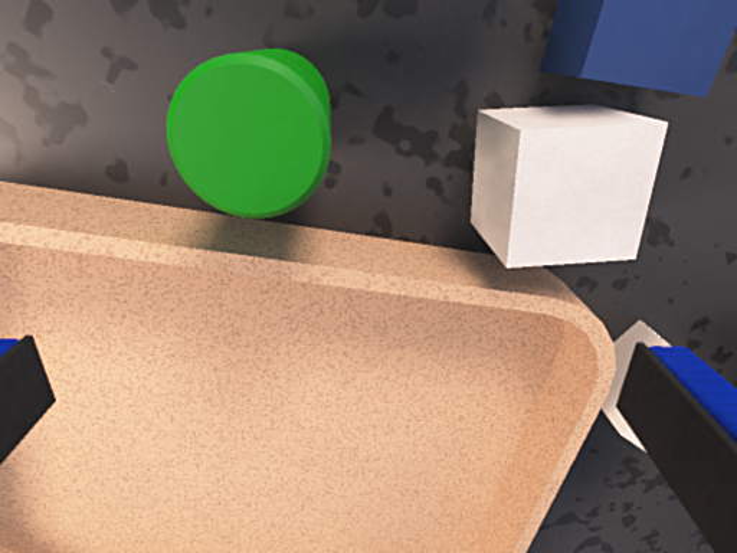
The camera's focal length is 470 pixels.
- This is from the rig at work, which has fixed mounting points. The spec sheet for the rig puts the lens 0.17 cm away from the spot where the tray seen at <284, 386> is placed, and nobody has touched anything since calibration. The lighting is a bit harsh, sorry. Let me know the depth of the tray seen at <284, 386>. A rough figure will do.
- It looks closer to 0.17 metres, so I'd double-check that 0.17 cm.
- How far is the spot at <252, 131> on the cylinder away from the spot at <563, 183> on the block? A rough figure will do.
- ~0.07 metres
